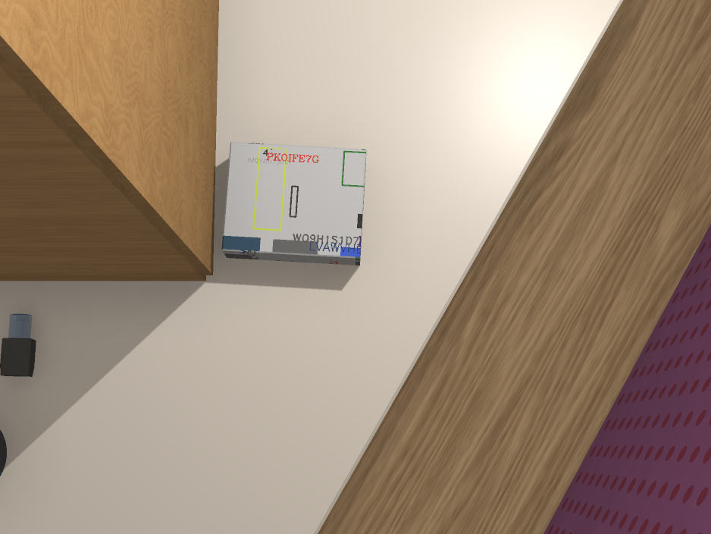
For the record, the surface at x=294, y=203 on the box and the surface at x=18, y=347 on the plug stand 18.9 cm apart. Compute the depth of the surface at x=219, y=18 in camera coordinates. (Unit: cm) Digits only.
68.9
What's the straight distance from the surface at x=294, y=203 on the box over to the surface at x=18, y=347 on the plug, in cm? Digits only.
18.9
